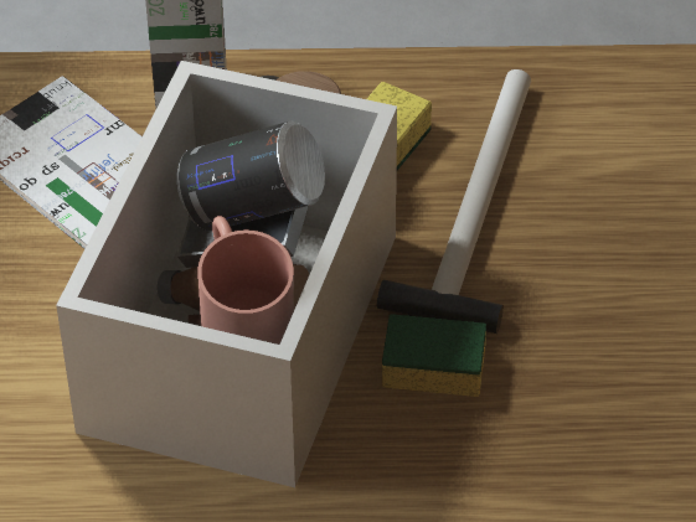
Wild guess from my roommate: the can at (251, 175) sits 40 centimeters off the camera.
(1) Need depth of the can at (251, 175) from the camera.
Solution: ~204 centimeters.
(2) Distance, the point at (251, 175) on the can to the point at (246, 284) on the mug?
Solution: ~9 centimeters.
